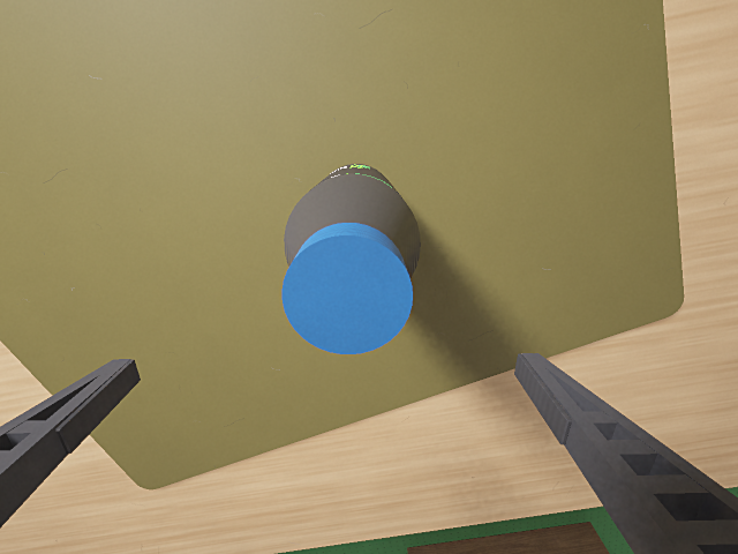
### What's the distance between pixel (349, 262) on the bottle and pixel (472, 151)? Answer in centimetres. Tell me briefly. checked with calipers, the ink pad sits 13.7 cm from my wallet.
Straight-line distance, pixel (349, 262) on the bottle to pixel (472, 151): 15.5 cm.

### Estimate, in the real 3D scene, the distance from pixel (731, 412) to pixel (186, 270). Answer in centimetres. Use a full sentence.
From pixel (731, 412) to pixel (186, 270) it is 43.5 cm.

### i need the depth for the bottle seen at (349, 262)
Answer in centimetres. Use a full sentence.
The camera is separated from the bottle seen at (349, 262) by 7.4 cm.

